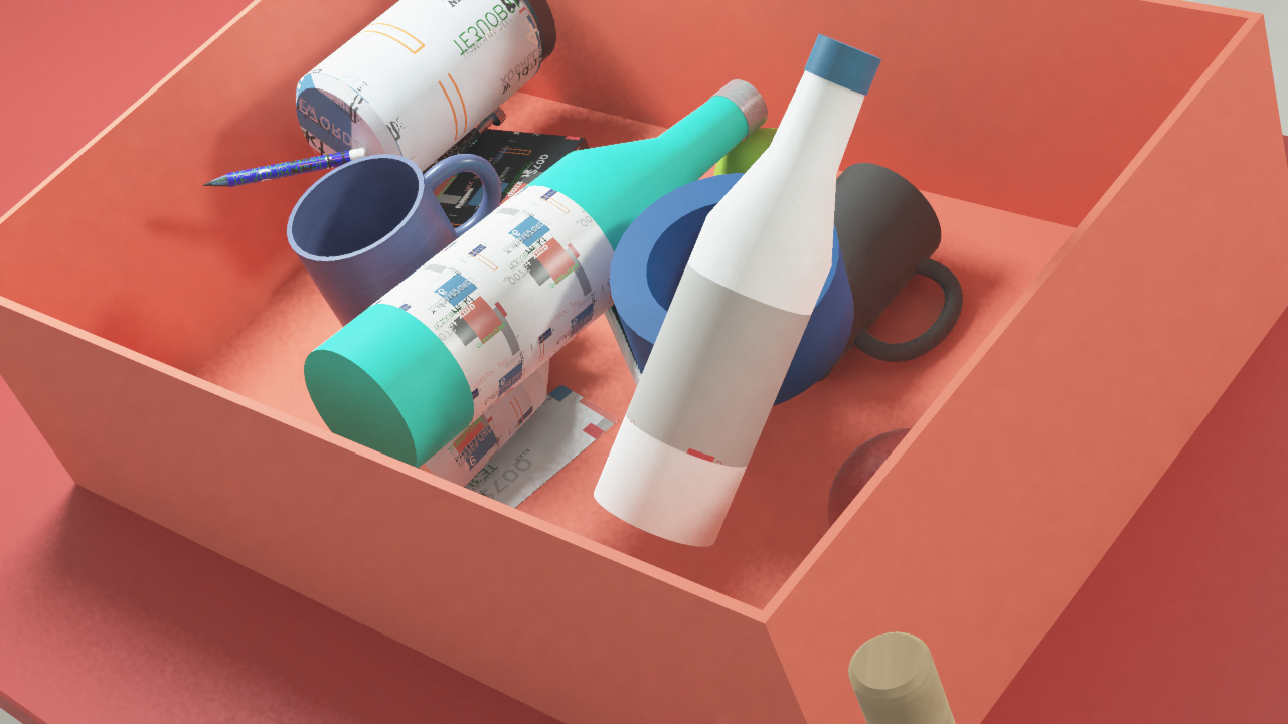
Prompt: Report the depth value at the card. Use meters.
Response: 1.23 m

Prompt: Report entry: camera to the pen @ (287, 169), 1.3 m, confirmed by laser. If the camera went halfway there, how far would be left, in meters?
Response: 0.65 m

